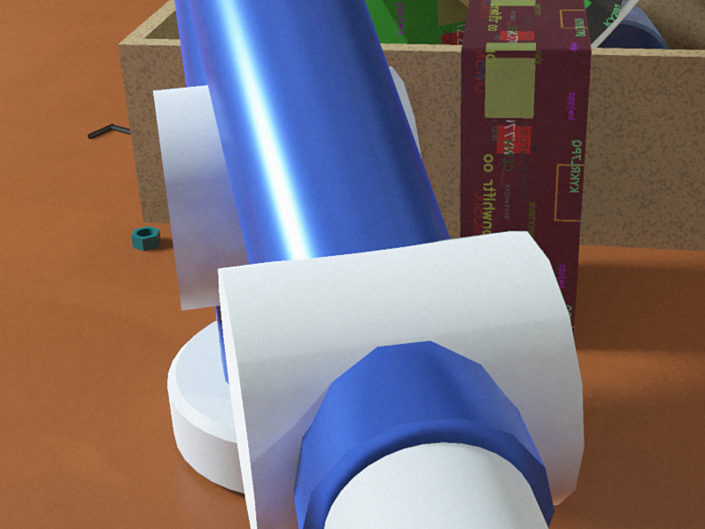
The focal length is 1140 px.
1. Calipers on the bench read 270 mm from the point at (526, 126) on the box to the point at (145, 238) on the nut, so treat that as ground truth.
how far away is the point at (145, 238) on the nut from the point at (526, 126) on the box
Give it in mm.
270
